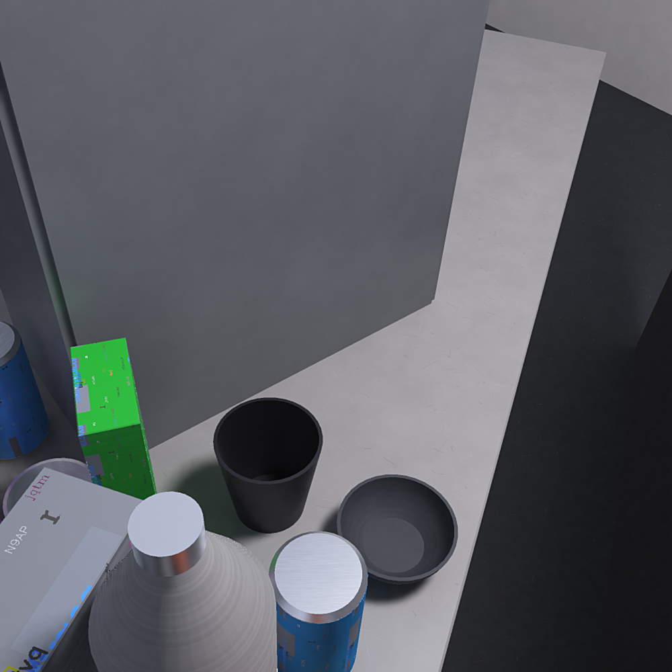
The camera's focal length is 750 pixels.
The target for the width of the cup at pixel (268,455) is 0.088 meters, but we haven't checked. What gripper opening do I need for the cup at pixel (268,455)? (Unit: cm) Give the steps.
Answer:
Depth ≈ 60.2 cm
Edges: (214, 448), (312, 477)
Span in pixels = √((312 - 214)² + (477 - 448)²) = 102 px
Real span = depth · span in pixels / focal length = 60.2 · 102 / 750 = 8.2 cm
